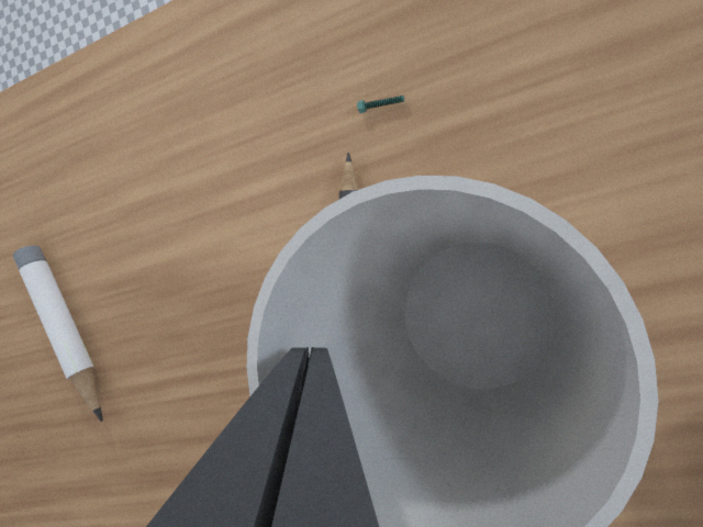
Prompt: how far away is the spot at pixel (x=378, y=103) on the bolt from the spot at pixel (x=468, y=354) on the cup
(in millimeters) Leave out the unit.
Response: 108

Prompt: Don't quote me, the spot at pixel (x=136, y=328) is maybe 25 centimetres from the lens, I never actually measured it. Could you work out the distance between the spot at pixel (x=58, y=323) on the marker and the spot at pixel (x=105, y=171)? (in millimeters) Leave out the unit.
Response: 85

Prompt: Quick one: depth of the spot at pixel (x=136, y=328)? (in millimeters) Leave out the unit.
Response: 269

